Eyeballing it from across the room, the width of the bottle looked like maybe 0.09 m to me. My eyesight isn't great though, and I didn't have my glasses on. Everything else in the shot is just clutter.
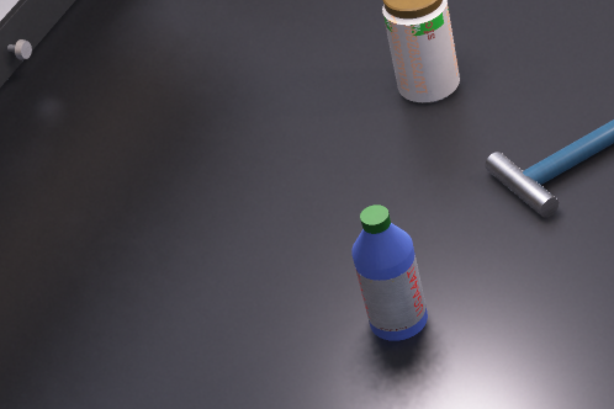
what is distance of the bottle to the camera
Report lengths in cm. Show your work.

Real size ≈ 6.2 cm
Endpoints: (359, 279), (417, 265)
Size in the image = √((417 − 359)² + (279 − 265)²) = 60 px
Focal length ≈ 1520 px
Distance from the camera = focal length × real size ÷ size in the image = 1520 × 6.2 ÷ 60 = 157.1 cm
